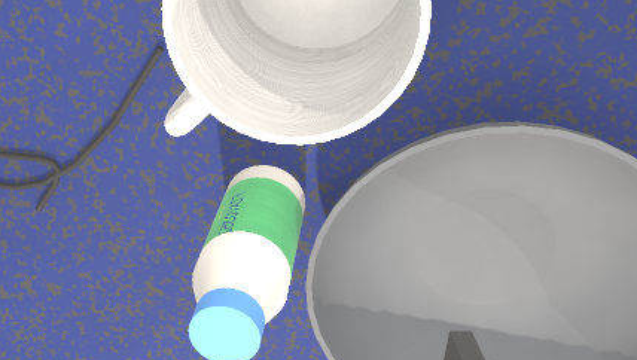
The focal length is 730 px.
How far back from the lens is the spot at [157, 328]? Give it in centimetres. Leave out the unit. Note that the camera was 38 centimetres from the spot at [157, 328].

38

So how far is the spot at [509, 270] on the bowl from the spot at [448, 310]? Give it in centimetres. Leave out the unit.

3.4

